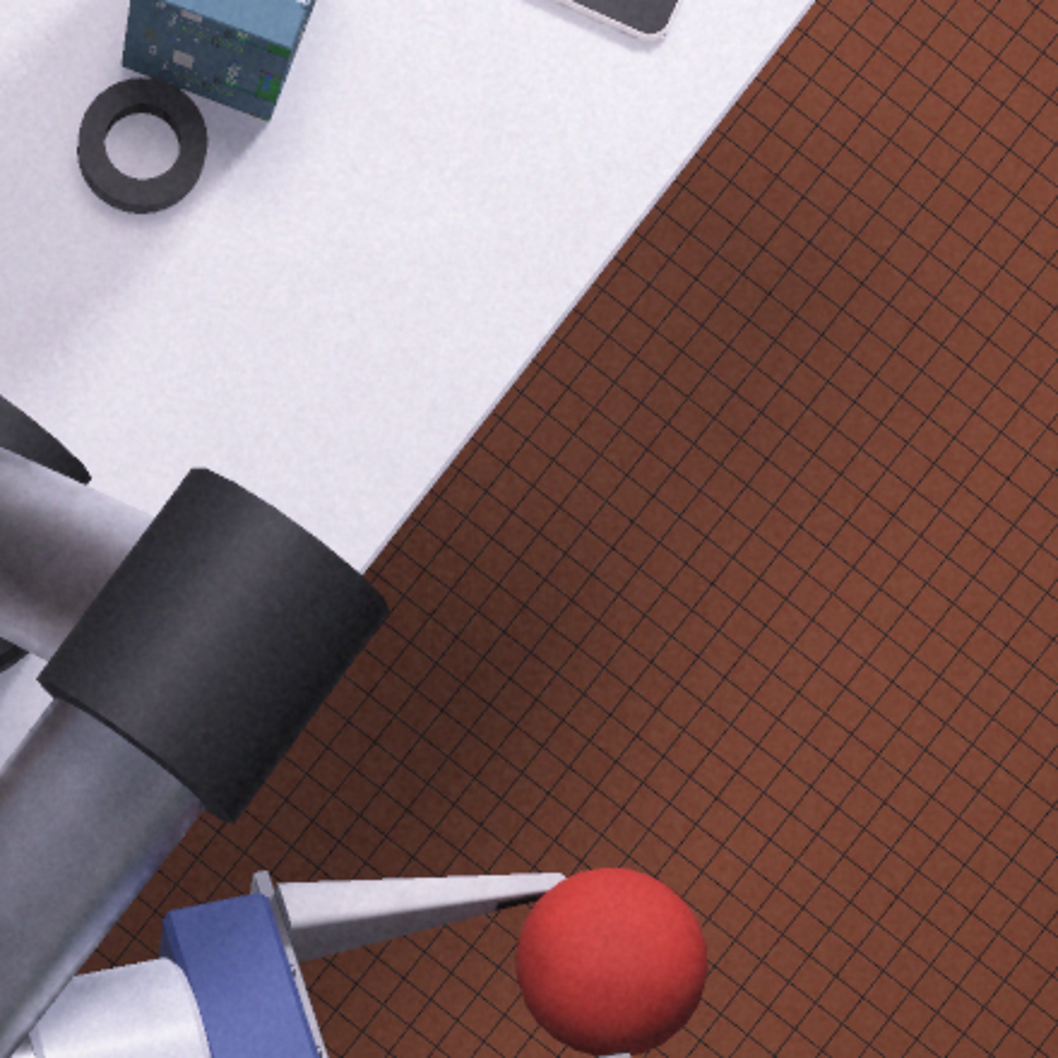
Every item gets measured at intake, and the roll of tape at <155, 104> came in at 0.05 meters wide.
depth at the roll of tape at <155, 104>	1.82 meters
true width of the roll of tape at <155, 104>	0.05 meters
